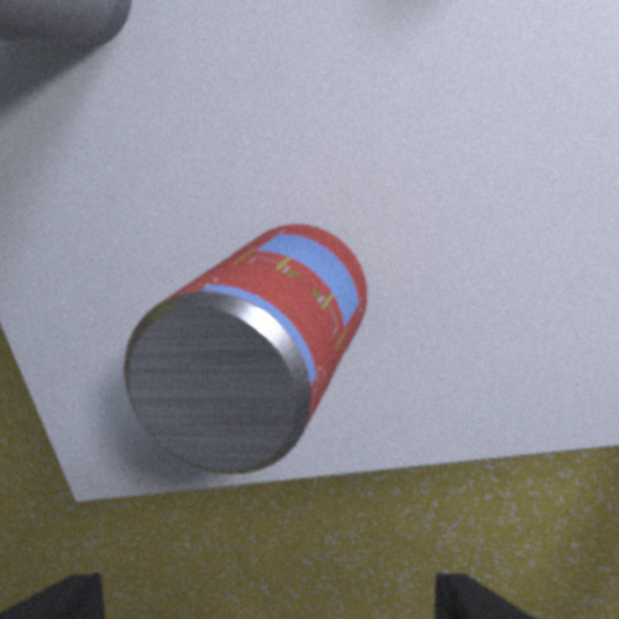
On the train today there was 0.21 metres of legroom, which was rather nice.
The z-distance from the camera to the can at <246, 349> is 0.208 metres.
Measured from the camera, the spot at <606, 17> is 0.267 metres away.
